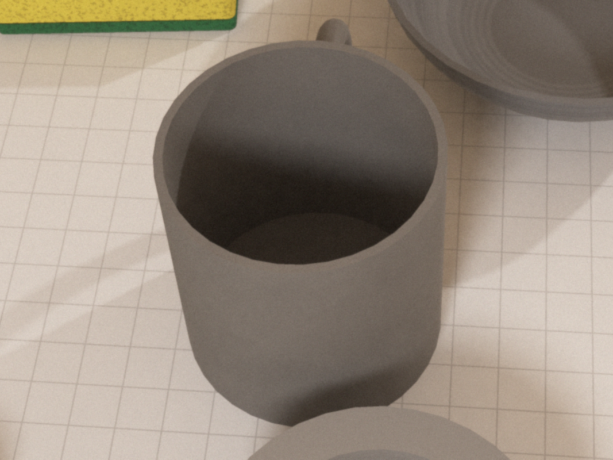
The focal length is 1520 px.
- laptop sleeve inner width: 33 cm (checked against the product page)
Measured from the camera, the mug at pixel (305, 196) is 56.4 cm away.
